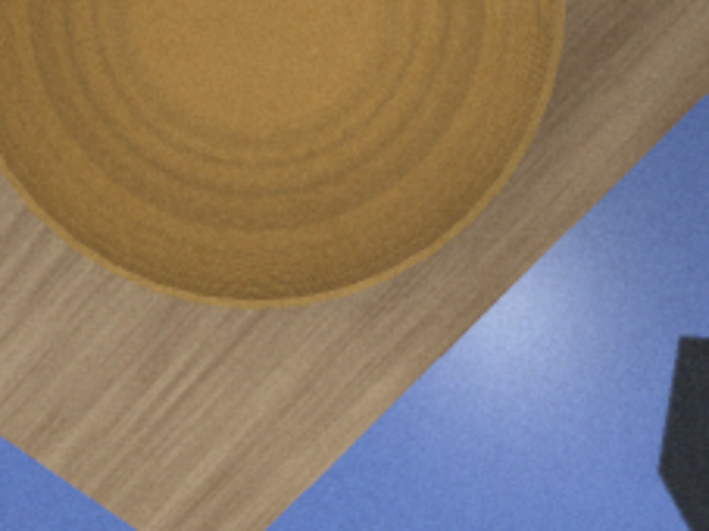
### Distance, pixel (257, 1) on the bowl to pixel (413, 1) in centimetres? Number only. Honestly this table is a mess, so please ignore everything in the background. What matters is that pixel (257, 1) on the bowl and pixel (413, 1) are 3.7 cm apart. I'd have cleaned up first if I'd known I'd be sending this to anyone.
3.7

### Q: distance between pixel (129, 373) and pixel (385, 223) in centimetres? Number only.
8.5

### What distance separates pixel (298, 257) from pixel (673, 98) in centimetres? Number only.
10.1

